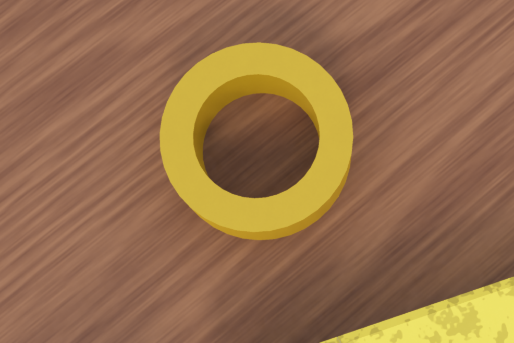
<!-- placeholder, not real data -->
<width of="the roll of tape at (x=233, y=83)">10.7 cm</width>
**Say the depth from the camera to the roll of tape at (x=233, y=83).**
25.5 cm

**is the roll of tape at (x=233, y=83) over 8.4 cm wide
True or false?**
false

